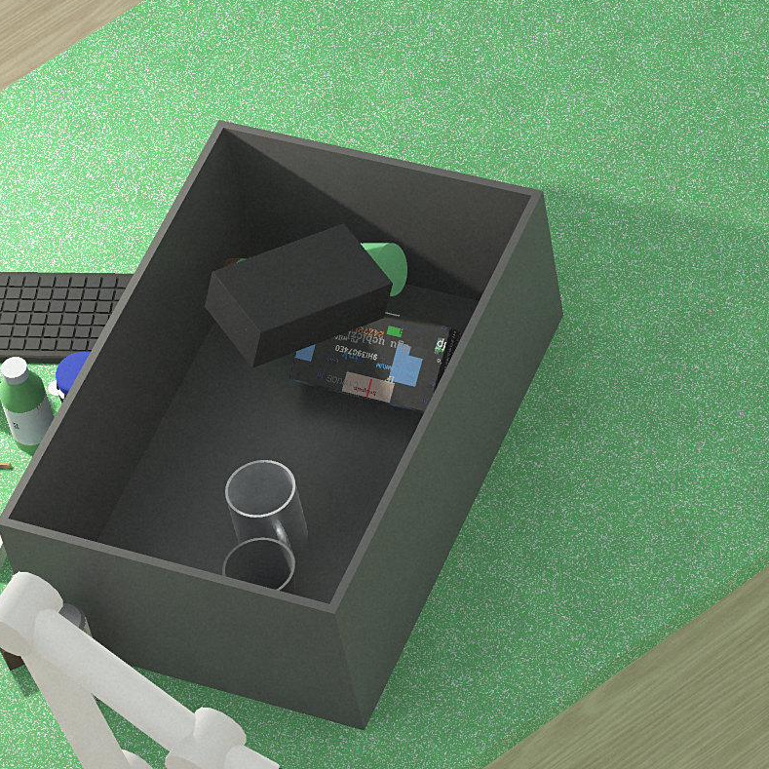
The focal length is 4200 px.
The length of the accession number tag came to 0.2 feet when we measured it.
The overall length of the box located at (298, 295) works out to 0.6 feet.
